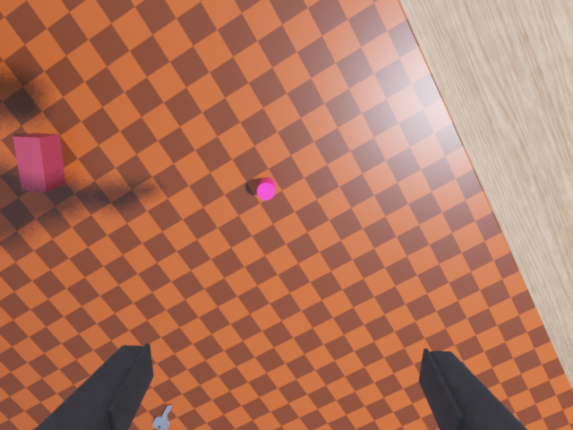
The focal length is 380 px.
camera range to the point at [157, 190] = 39.2 centimeters
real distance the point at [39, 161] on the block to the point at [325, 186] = 27.2 centimeters
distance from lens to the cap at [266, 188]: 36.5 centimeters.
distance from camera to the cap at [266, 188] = 36.5 centimeters
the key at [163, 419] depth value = 47.9 centimeters
